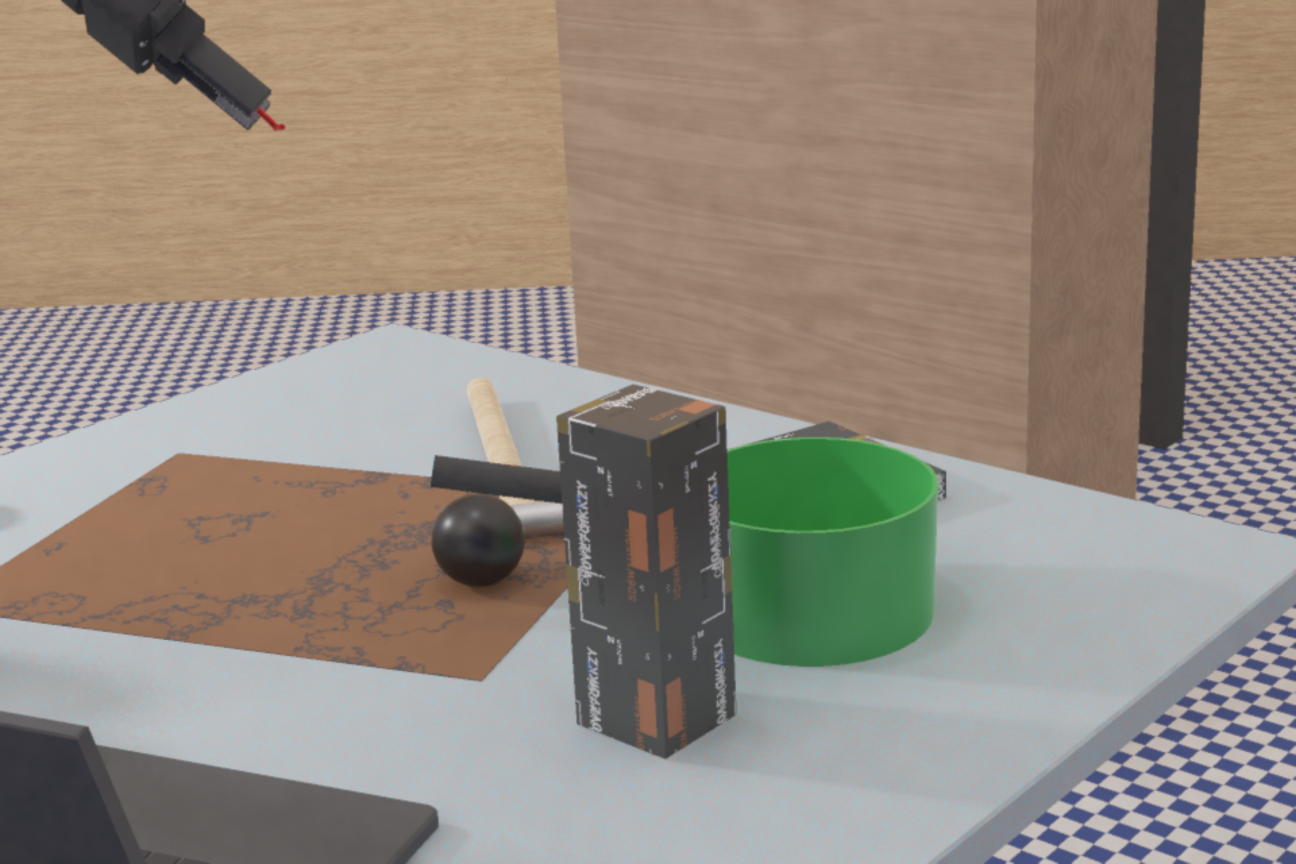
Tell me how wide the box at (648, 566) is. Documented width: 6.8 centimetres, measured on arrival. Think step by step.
True size = 6.8 cm (given)
There's nothing to calculate: the width is 6.8 cm.
